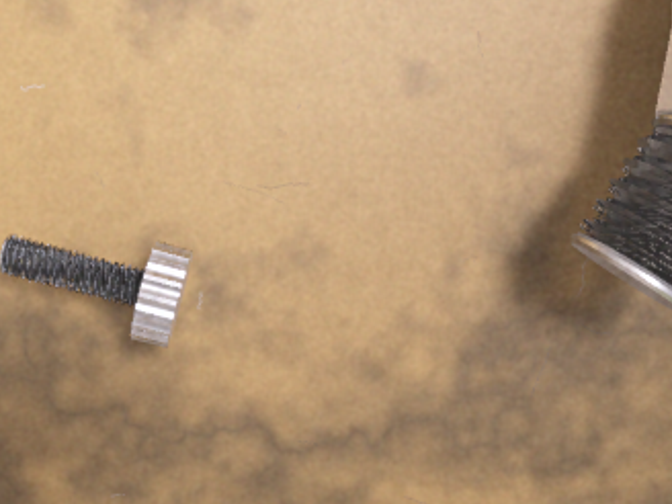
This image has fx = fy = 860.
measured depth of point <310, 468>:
18 centimeters
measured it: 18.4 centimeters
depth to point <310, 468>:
18.4 centimeters
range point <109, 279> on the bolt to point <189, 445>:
4.3 centimeters
